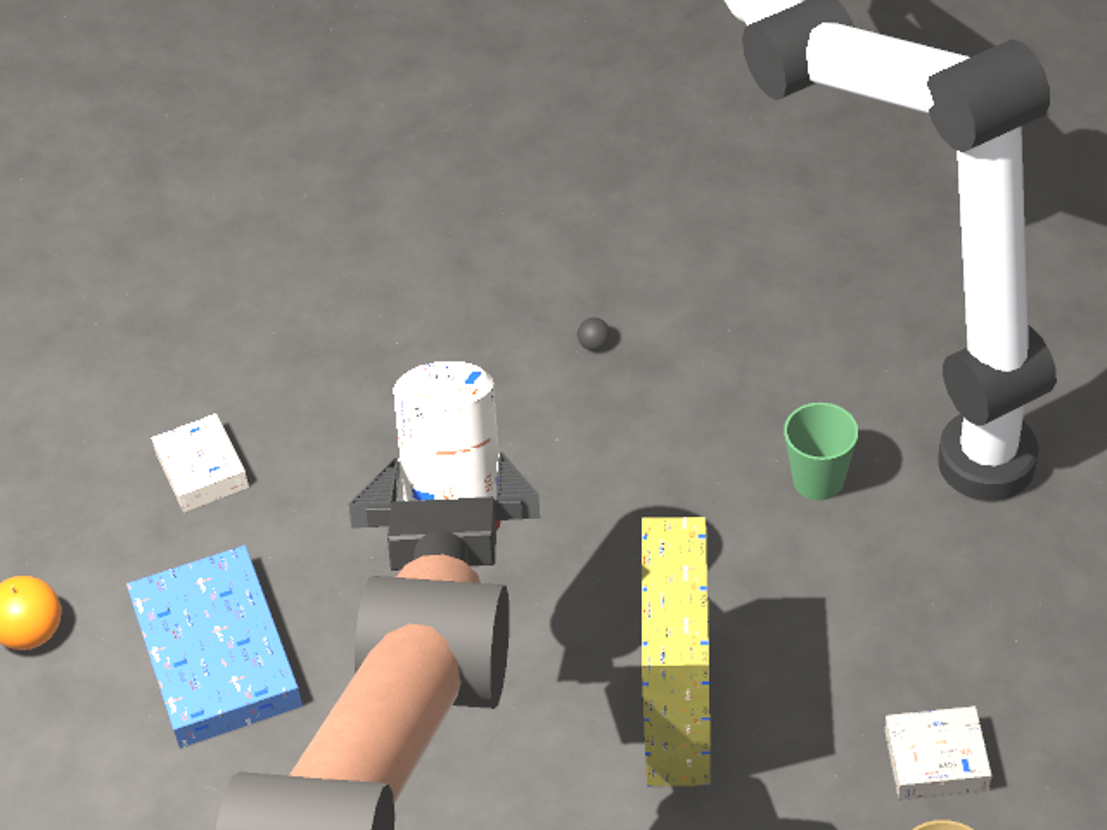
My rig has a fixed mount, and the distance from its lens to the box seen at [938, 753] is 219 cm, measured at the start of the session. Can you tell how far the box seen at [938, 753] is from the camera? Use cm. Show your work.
Depth = 219.0 cm (your figure)
No estimate is needed, so the answer is 219.0 cm.
